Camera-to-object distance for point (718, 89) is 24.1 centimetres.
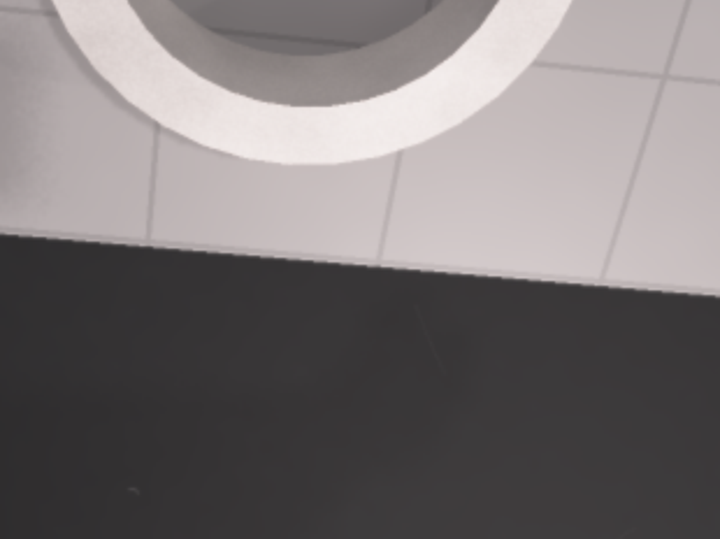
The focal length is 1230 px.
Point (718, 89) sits 24.1 centimetres from the camera.
